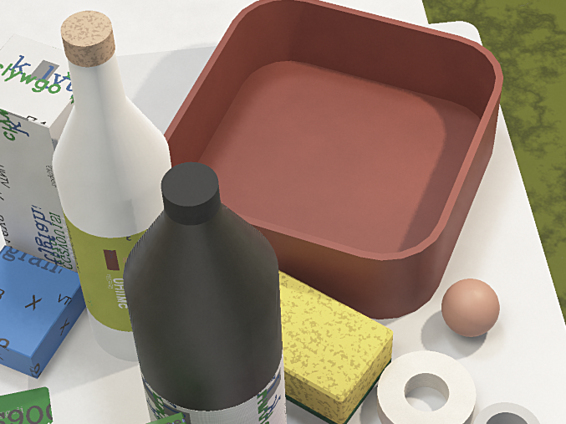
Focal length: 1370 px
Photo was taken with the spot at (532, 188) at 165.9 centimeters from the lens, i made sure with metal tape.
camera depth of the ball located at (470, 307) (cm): 85.6
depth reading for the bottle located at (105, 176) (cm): 74.5
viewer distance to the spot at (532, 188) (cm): 165.9
